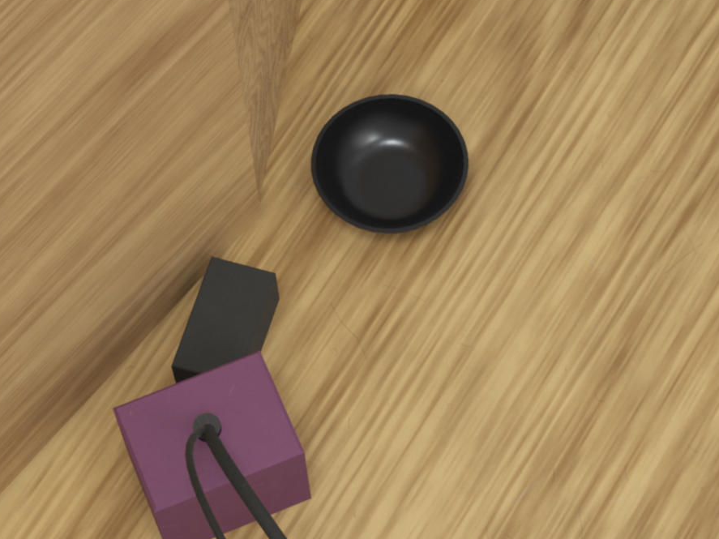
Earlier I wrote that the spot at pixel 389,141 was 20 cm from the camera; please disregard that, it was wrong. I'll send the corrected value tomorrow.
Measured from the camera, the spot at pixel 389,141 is 145 cm away.
